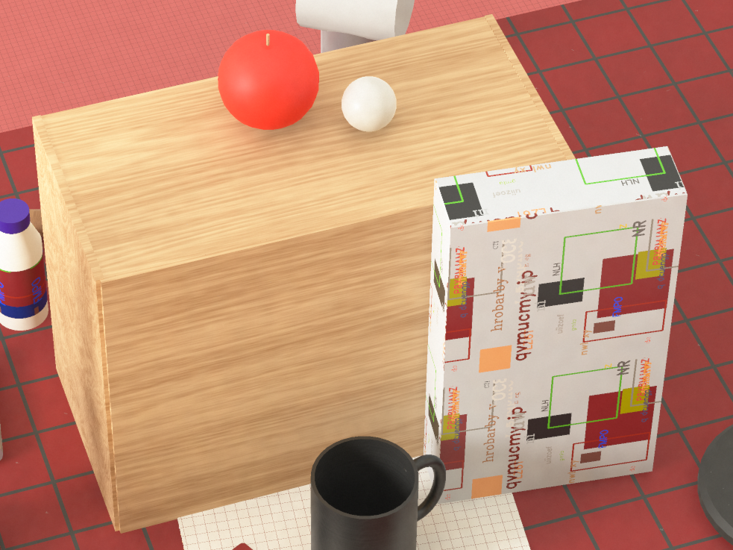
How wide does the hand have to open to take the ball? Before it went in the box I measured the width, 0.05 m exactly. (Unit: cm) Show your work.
Real span ≈ 5.0 cm (your figure)
So the width is 5.0 cm.
